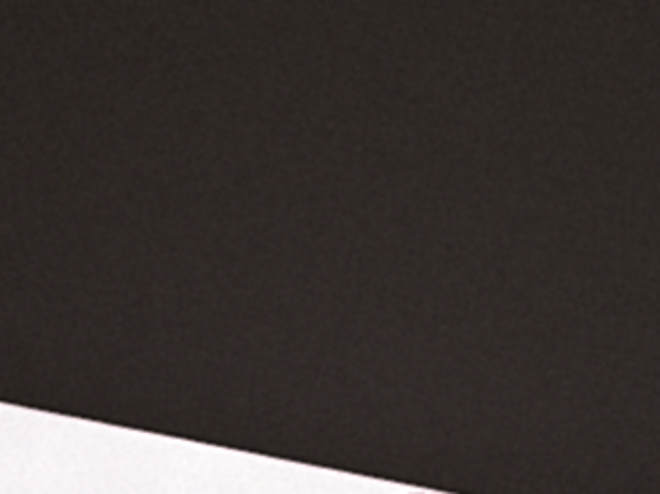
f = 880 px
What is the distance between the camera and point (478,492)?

1.29 m

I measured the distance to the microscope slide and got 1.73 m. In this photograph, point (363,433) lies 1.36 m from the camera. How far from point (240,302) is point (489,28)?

0.72 m

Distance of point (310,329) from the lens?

1.46 m

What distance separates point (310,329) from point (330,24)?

0.66 m

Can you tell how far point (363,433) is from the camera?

1.36 m

